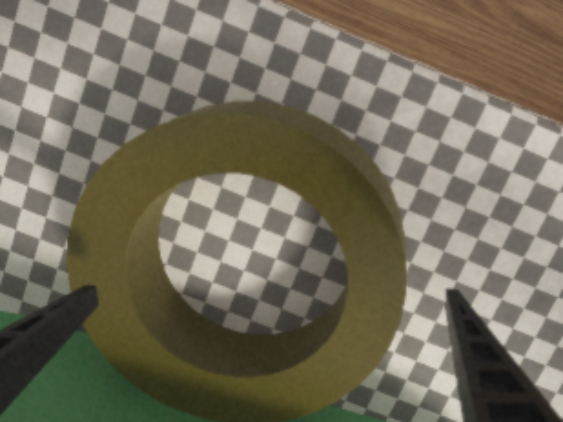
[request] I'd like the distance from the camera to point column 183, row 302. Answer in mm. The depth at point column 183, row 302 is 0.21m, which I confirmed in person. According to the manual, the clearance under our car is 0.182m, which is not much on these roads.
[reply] Using the given value, 210mm.
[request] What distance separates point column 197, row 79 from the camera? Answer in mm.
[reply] That's 176mm.
